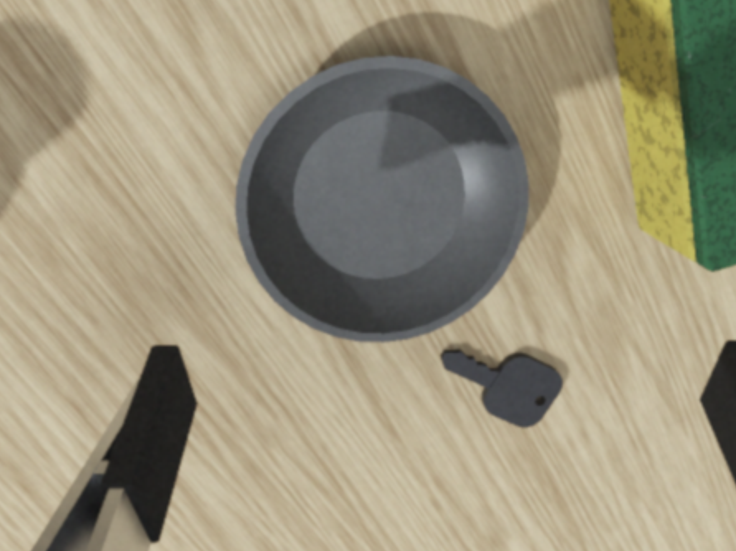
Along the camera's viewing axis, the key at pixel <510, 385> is 9 inches out.
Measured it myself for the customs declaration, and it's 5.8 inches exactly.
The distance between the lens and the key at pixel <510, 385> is 5.8 inches.
